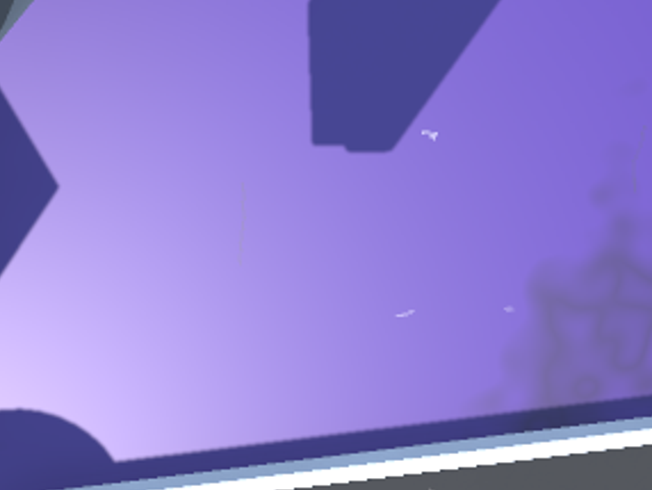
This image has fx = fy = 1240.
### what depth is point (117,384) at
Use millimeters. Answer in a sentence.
The z-distance from the camera to point (117,384) is 212 mm.

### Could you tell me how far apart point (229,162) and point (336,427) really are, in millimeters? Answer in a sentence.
The straight-line distance between point (229,162) and point (336,427) is 50 mm.

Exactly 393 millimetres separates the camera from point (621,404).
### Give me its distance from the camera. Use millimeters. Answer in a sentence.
Along the camera's viewing axis, point (621,404) is 393 mm out.

